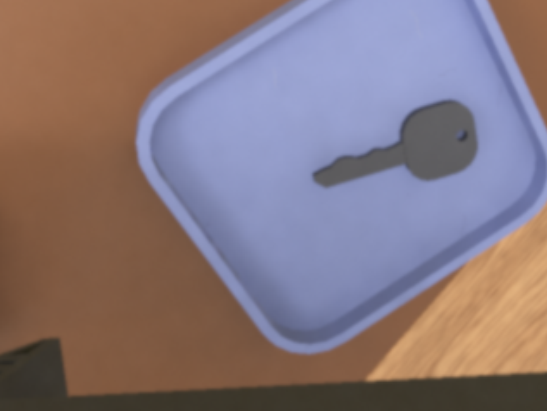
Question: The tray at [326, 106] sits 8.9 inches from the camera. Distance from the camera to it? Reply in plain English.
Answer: 8.9 inches, as you mentioned.

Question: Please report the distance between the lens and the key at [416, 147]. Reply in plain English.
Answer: That's 9.2 inches.

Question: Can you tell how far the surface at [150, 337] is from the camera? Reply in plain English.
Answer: 9.8 inches.

